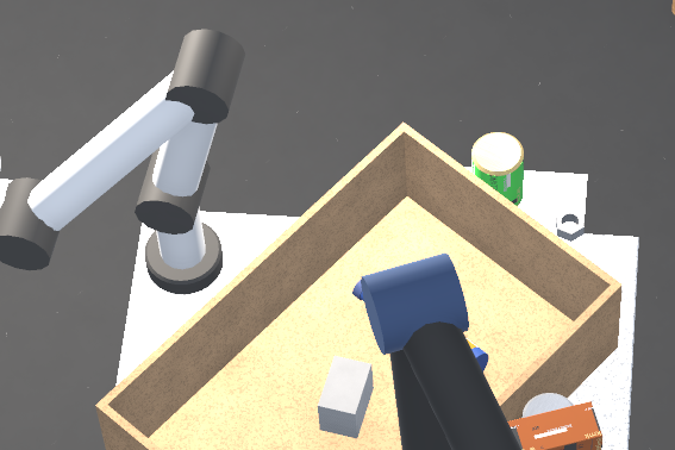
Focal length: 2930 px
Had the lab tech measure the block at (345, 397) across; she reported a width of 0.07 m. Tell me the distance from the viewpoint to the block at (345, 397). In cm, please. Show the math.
True size = 7.0 cm (from the question)
Endpoints: (323, 389), (368, 404)
Apparent size = √((368 - 323)² + (404 - 389)²) = 47 px
Depth = focal length × true size / apparent size = 2930 × 7.0 / 47 = 436.4 cm
